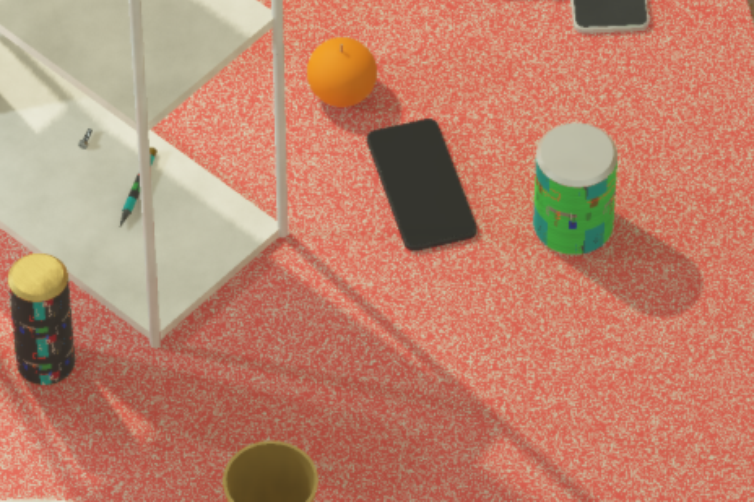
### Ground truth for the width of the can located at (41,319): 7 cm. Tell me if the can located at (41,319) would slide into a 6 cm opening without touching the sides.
no

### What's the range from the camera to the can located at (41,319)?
570 cm

